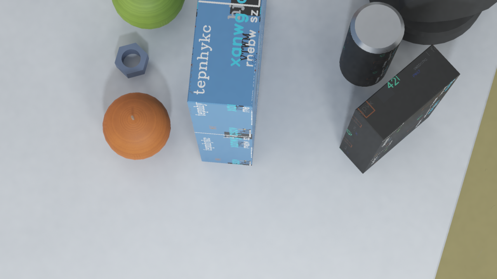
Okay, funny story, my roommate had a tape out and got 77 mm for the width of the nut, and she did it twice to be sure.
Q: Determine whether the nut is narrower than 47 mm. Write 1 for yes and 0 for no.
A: 0
